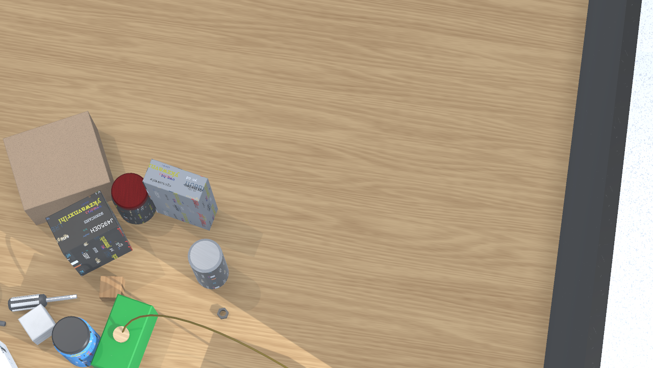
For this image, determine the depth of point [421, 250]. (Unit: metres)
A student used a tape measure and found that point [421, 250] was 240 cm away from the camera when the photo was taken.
2.4
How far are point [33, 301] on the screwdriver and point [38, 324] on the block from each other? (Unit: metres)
0.05
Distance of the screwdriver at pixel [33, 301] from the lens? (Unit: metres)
2.36
